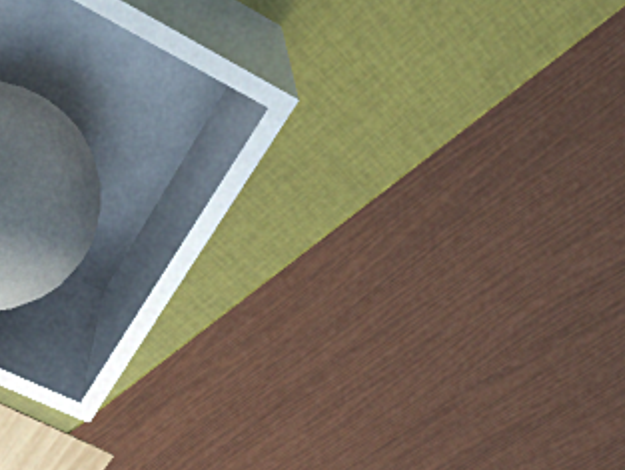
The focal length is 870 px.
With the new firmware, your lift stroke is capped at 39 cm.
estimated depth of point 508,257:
117.3 cm
